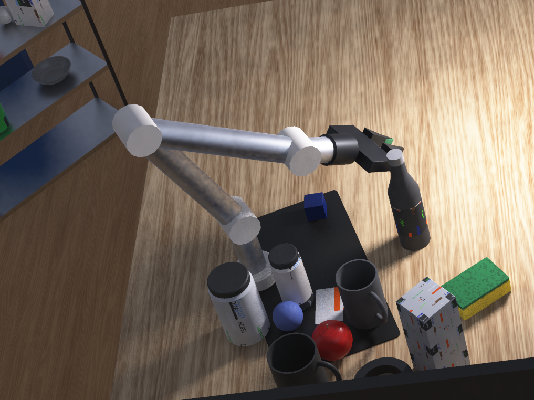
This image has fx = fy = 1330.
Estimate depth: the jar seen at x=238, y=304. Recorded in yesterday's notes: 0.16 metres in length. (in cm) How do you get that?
Physical span = 16.0 cm (your figure)
Edge pixels: (222, 264), (253, 344)
Span in pixels = sqrt((253 - 222)^2 + (344 - 264)^2) = 86 px
Distance from the camera = focal length * physical span / span in pixels = 1330 * 16.0 / 86 = 247.4 cm
